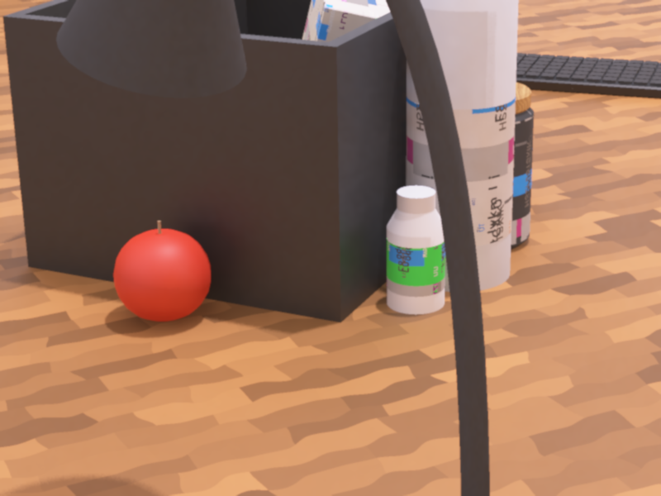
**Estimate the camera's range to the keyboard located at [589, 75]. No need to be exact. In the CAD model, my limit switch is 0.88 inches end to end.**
~69 inches

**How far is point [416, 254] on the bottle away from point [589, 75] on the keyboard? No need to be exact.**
~29 inches

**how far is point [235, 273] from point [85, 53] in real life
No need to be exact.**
~16 inches

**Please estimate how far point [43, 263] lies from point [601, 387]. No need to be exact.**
~20 inches

